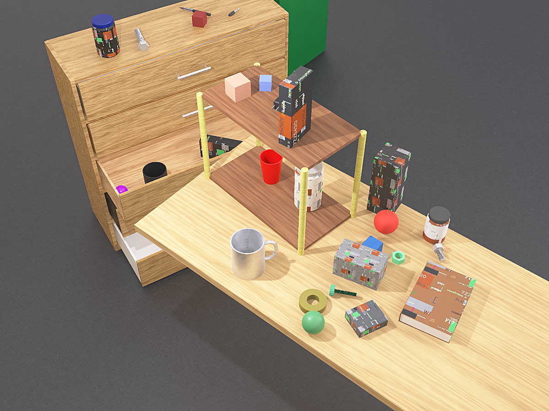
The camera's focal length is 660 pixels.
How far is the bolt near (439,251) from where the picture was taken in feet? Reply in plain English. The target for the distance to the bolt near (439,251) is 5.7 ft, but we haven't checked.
Looks like 5.8 ft.
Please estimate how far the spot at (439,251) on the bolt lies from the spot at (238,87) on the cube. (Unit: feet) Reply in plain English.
Somewhere around 2.3 ft.
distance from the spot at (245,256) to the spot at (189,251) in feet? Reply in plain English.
About 0.7 ft apart.
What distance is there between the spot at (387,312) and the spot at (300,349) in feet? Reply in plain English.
Around 2.7 ft.
